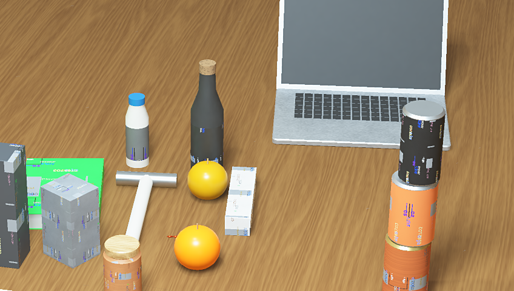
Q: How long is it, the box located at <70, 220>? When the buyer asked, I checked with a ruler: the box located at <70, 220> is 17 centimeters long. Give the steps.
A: True size = 17.0 cm (from the question)
There's nothing to calculate: the length is 17.0 cm.
